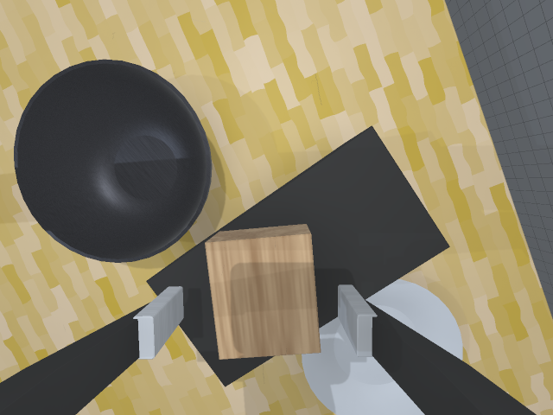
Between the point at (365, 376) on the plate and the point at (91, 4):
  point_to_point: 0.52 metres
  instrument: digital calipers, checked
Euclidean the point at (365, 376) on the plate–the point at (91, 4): 0.52 metres.
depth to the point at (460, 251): 0.29 metres.
